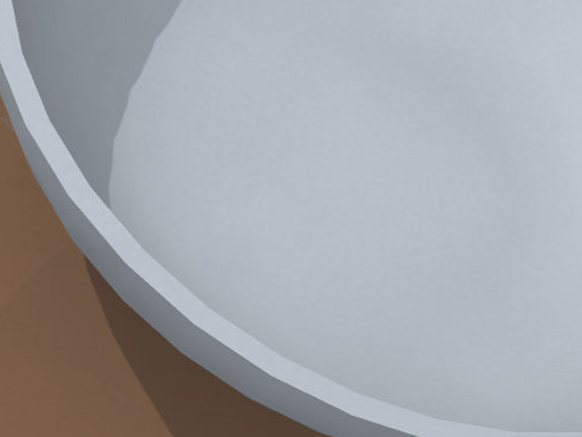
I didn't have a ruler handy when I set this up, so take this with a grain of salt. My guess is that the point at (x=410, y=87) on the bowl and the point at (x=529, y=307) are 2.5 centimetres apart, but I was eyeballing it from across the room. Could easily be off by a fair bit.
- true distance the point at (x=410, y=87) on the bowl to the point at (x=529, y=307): 3.5 centimetres.
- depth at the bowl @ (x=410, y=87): 37.2 centimetres.
